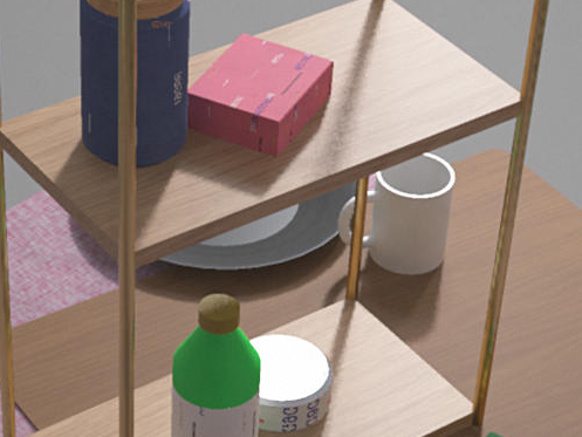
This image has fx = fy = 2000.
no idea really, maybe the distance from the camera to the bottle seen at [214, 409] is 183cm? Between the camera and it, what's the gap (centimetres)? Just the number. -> 145
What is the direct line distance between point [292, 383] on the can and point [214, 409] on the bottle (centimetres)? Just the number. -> 14
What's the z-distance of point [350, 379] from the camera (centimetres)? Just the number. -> 164
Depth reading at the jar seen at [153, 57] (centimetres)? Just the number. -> 129
